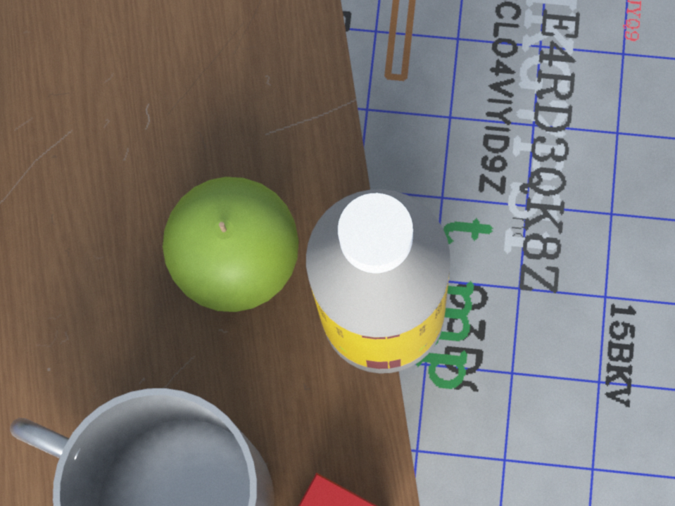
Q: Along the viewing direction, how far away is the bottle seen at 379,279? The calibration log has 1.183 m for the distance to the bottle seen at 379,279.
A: 1.183 m
